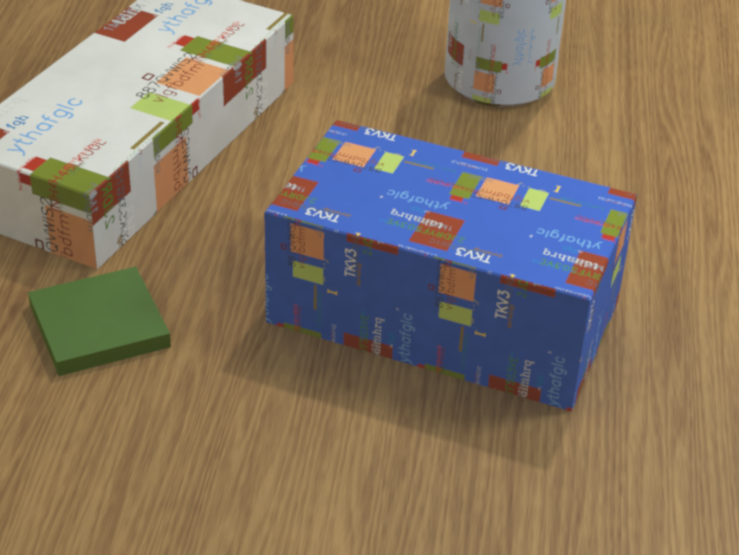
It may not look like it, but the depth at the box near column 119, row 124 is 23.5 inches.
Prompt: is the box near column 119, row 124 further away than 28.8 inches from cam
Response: no

